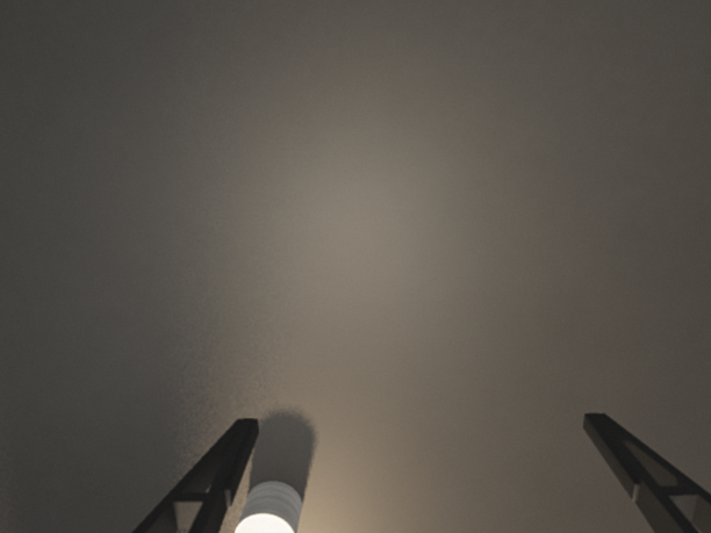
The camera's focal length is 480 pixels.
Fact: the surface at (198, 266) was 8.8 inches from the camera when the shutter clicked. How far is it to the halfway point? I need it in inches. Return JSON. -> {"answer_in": 4.4}
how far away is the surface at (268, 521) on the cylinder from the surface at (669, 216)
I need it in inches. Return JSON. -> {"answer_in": 9.1}
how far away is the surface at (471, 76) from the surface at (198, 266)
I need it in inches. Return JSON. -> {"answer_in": 5.7}
